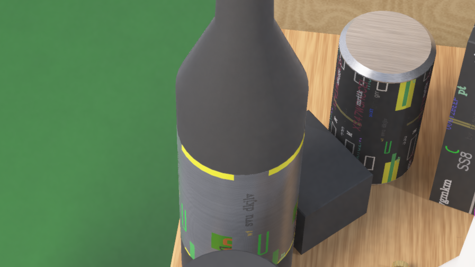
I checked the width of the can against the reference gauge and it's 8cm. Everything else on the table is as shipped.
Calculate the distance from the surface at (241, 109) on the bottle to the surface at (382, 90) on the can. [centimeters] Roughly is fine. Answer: 20
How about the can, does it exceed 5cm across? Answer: yes
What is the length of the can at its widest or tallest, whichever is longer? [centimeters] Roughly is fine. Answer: 14
